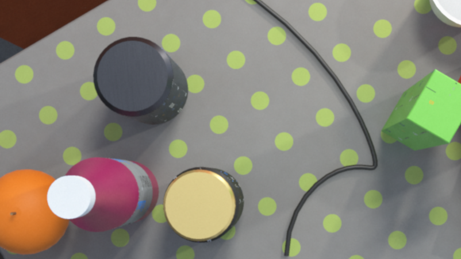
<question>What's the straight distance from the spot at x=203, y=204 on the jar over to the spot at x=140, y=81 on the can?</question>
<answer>about 11.3 cm</answer>
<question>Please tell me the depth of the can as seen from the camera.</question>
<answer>about 73.7 cm</answer>
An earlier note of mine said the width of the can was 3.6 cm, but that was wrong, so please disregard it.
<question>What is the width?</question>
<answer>about 6.5 cm</answer>
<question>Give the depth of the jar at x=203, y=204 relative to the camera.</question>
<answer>about 74.3 cm</answer>
